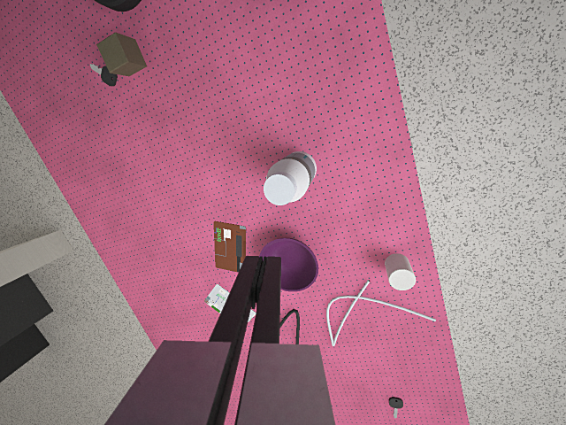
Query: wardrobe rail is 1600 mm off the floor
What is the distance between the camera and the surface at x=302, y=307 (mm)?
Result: Estimated at 415 mm.
